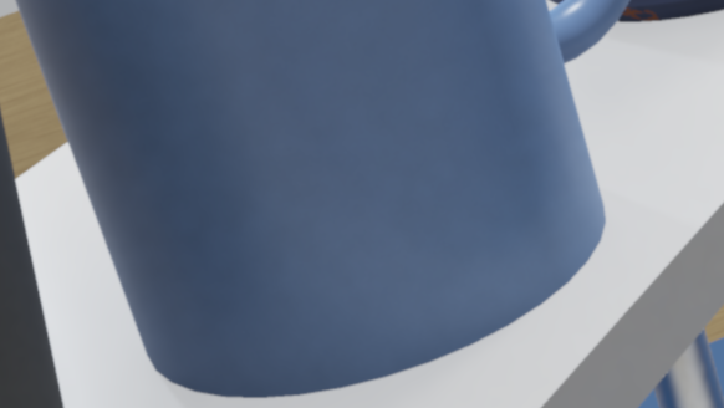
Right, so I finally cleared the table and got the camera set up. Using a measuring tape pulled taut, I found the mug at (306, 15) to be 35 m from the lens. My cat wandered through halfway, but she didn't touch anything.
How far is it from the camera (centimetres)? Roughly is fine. 35 m can't be right. It looks like about 35 centimeters.
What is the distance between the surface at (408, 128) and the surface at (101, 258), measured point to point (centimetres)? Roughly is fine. Roughly 11 centimeters.
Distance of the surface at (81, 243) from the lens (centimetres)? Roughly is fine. Roughly 47 centimeters.
